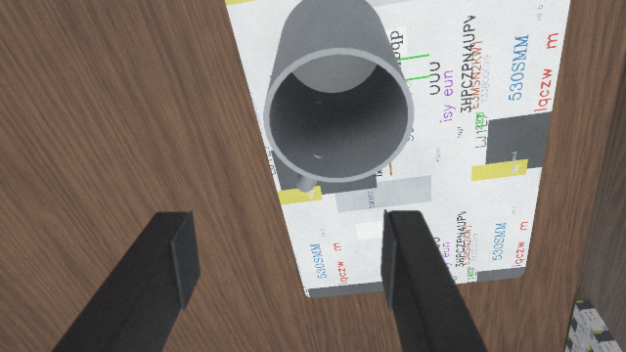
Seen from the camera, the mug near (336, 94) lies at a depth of 0.322 m.
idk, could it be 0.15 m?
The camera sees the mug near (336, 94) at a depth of 0.322 m.
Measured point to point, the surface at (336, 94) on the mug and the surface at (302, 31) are 0.098 m apart.
